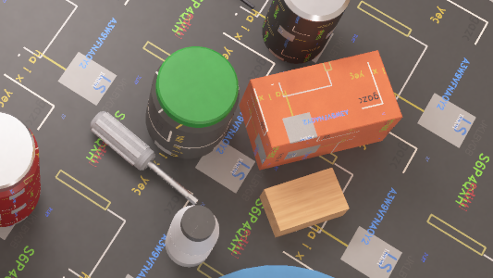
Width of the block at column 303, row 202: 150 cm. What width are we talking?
150 cm can't be right. It looks like about 4 cm.

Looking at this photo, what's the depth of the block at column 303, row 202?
about 113 cm

